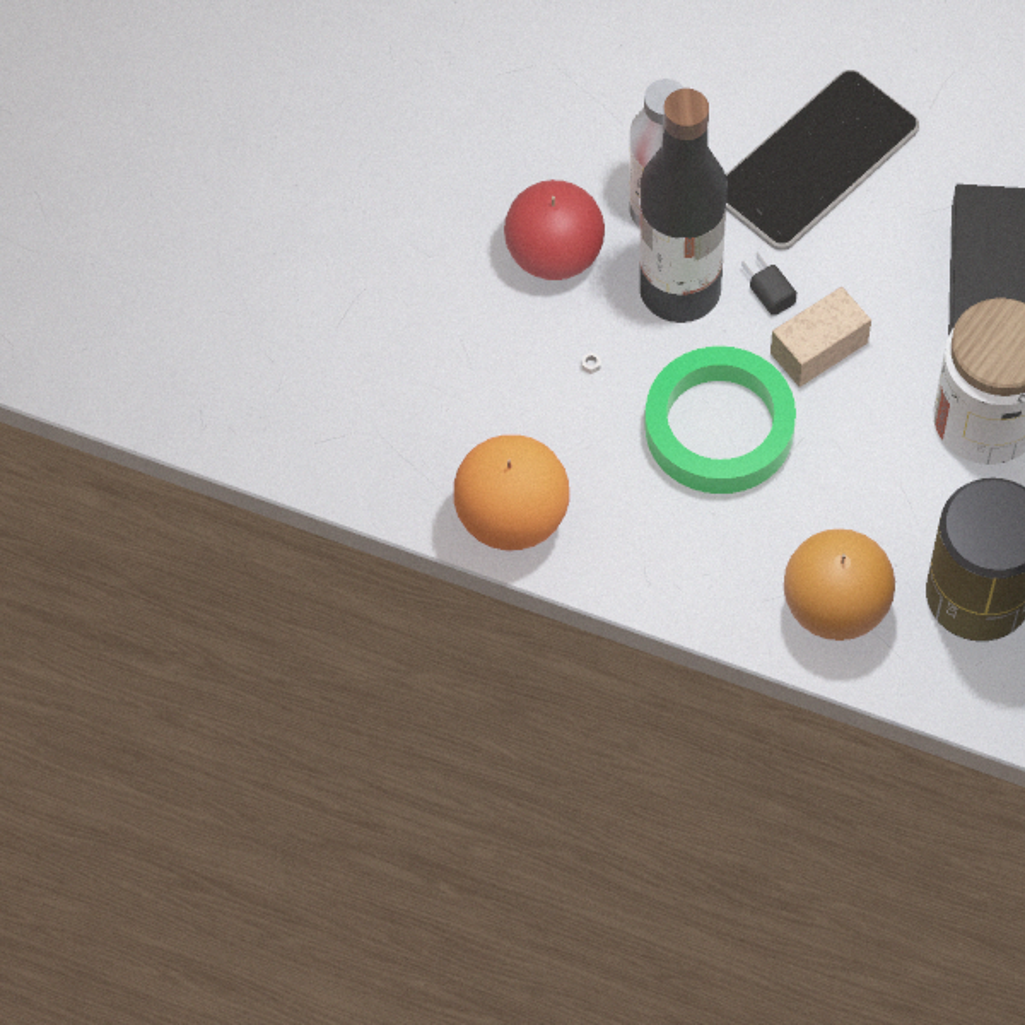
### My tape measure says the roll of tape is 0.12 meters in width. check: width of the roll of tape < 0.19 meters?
yes

